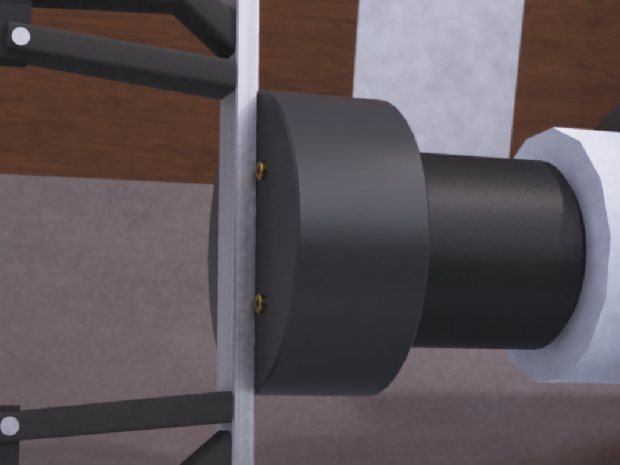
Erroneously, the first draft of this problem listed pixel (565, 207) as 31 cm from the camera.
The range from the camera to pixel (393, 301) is 36 cm.
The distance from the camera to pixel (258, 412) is 47.6 cm.
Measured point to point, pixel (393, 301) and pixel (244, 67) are 7.4 cm apart.
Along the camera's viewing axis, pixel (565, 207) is 39.2 cm out.
